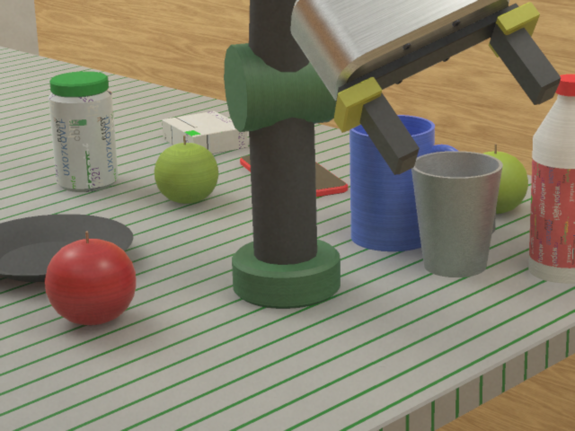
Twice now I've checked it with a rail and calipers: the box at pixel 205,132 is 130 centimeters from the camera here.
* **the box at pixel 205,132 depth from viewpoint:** 130 centimeters.
